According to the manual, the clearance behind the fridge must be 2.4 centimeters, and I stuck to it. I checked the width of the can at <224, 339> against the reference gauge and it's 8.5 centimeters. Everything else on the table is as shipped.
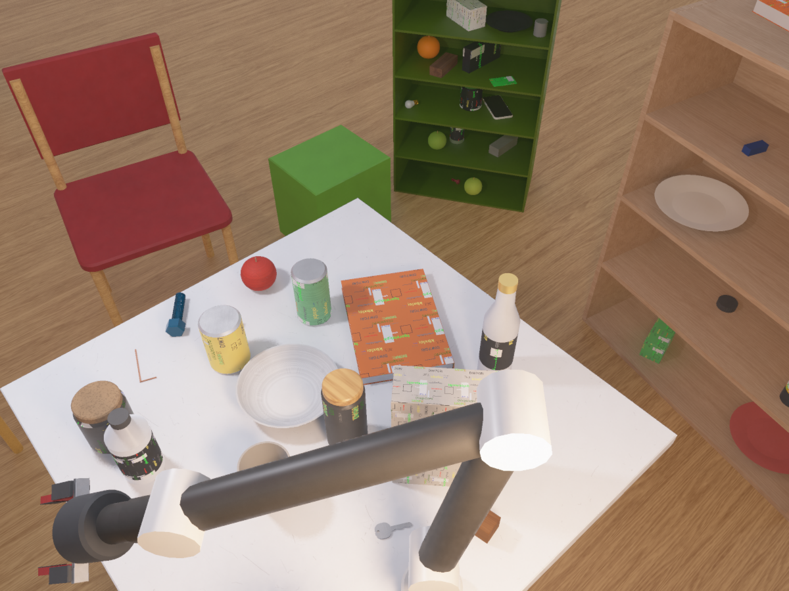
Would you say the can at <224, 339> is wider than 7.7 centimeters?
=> yes
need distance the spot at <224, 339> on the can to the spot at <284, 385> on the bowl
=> about 16.1 centimeters
